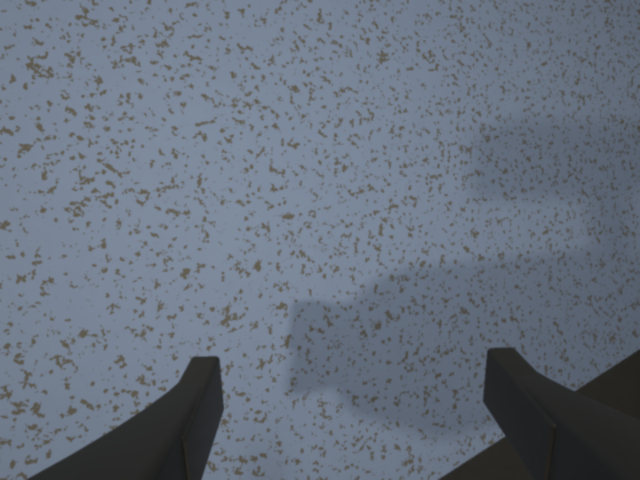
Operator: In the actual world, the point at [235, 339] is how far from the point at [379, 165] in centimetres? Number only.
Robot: 9.7
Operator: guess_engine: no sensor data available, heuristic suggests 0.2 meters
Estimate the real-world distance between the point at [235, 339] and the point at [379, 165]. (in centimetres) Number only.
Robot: 9.7
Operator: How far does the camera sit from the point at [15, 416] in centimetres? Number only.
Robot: 12.8
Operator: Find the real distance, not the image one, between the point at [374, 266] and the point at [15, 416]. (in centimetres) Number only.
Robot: 13.9
